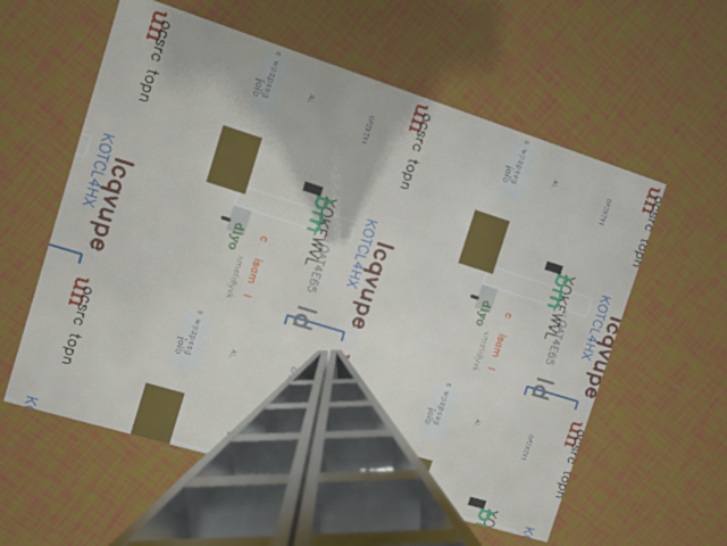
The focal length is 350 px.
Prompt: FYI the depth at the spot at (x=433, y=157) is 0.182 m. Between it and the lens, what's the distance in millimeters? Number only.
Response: 182

